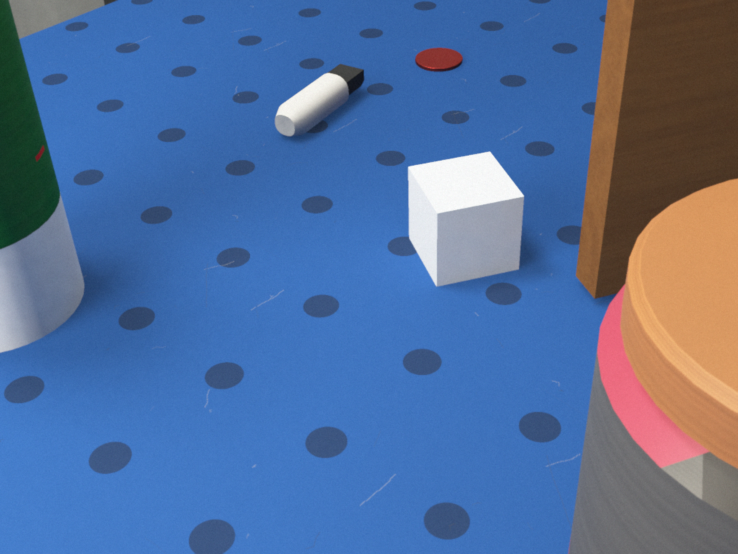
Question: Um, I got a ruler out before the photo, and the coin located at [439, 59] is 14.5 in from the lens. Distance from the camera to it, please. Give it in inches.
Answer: 14.5 in

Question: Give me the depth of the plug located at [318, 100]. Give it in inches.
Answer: around 13 in

